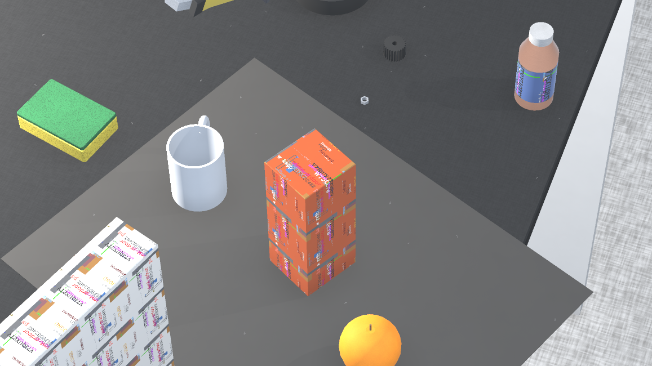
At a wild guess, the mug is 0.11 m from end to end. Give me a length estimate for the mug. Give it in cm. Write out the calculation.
Distance from the camera: about 218.4 cm
Endpoints: (192, 124), (202, 211)
Apparent size = sqrt((202 - 192)^2 + (211 - 124)^2) = 88 px
Focal length: about 1790 px
Real size = distance from the camera * apparent size / focal length = 218.4 * 88 / 1790 = 10.7 cm
